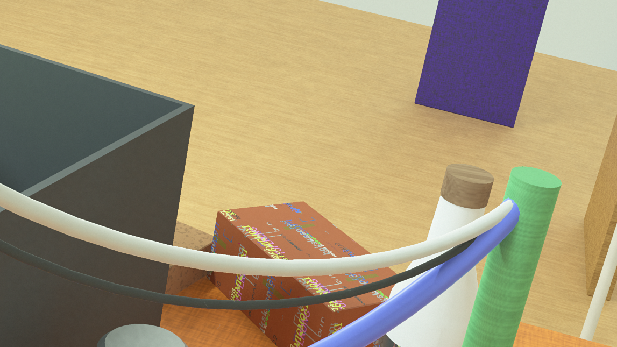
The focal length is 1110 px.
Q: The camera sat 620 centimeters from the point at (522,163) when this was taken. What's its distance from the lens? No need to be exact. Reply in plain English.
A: It's 620 centimeters away.
